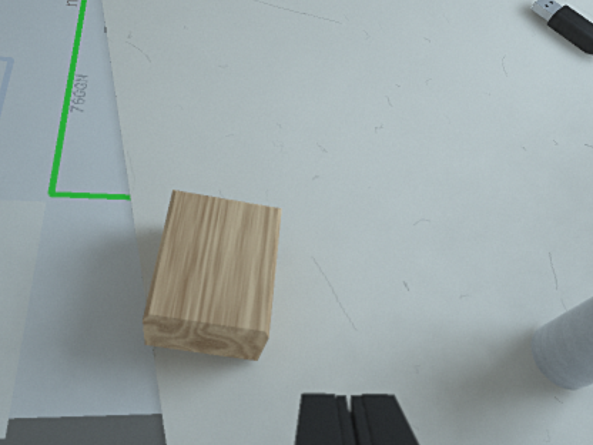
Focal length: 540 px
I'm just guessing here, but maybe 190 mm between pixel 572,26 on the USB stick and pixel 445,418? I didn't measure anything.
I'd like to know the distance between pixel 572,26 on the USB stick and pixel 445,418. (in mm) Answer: about 220 mm
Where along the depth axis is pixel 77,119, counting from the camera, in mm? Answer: about 206 mm
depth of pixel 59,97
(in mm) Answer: about 209 mm
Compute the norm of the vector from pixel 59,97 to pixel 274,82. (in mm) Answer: about 88 mm
